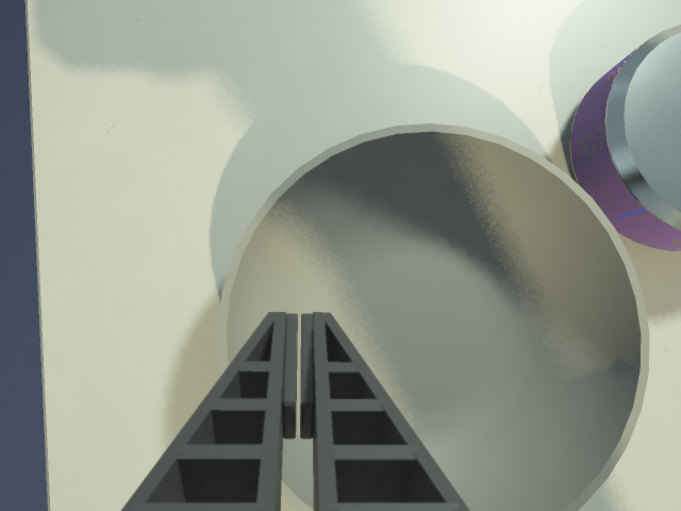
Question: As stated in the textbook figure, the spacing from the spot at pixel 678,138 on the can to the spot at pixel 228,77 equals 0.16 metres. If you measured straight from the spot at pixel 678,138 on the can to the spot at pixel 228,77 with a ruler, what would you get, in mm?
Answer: 160 mm

